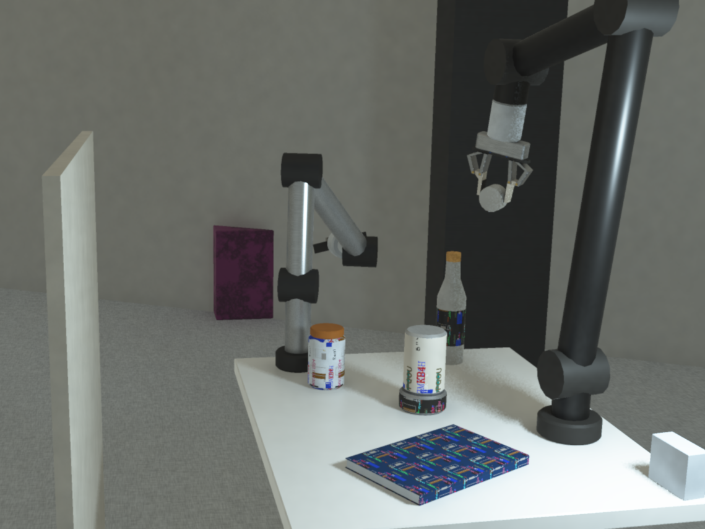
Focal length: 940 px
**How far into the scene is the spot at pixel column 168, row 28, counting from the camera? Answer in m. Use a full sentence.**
Measured from the camera, the spot at pixel column 168, row 28 is 4.54 meters away.

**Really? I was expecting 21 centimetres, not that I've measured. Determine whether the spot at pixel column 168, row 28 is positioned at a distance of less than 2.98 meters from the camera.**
No.

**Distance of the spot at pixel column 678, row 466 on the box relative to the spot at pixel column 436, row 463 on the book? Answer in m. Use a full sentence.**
Measured point to point, the spot at pixel column 436, row 463 on the book and the spot at pixel column 678, row 466 on the box are 0.35 meters apart.

